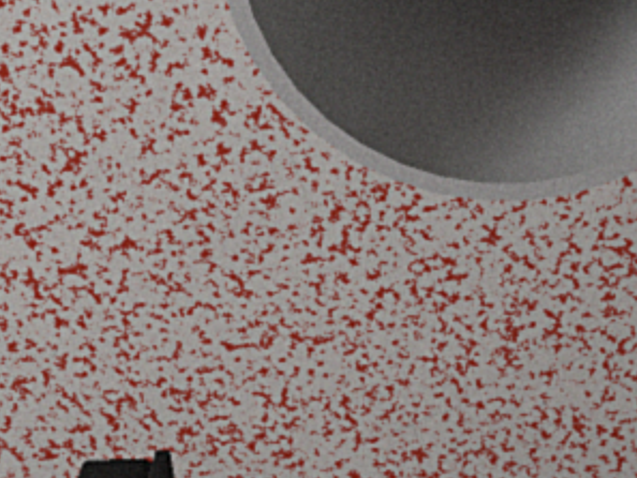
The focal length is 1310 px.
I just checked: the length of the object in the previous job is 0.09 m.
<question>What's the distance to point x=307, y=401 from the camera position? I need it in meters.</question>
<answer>It's about 0.348 m away.</answer>
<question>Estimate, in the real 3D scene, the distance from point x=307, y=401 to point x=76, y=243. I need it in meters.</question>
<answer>Around 0.073 m.</answer>
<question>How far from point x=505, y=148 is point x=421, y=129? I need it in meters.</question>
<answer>My estimate is 0.014 m.</answer>
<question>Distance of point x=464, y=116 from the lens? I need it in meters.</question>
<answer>The depth is 0.214 m.</answer>
